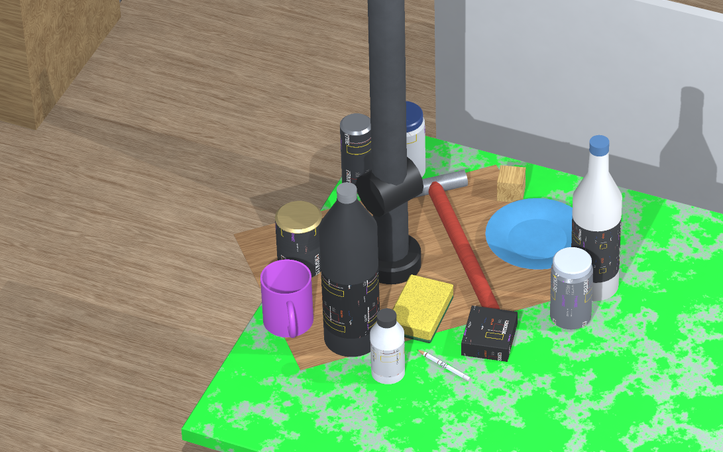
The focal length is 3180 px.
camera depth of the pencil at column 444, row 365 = 488 centimeters
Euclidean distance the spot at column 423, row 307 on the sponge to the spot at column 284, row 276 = 22 centimeters
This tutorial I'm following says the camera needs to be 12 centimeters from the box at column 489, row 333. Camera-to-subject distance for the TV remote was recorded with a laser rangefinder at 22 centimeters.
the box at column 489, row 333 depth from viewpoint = 490 centimeters
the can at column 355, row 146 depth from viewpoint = 511 centimeters
